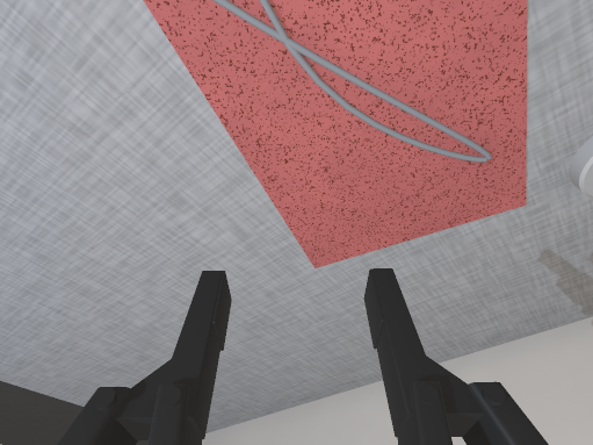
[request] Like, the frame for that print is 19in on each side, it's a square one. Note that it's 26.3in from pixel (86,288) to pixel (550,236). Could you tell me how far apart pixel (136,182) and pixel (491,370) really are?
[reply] 26.6in.
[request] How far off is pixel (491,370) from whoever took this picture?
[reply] 24.7in.
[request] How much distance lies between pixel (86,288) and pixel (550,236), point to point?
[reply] 26.3in.
